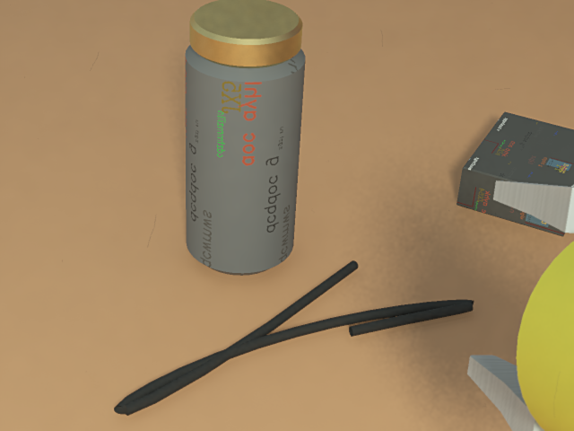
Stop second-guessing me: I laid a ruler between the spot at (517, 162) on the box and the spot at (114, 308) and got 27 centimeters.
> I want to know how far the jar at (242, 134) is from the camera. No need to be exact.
53 centimeters
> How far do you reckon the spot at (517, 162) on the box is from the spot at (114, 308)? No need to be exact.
27 centimeters
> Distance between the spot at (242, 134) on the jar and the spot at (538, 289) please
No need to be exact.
28 centimeters
